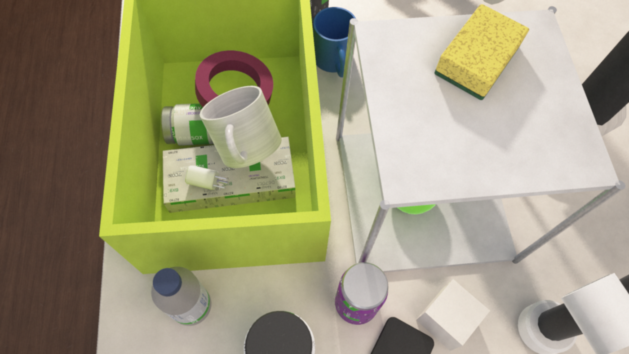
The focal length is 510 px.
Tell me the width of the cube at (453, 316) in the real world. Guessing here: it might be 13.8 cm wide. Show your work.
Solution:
Distance ≈ 64.5 cm
Endpoints: (433, 299), (472, 332)
Apparent span = √((472 - 433)² + (332 - 299)²) = 51 px
Real span = distance · apparent span / focal length = 64.5 · 51 / 510 = 6.5 cm
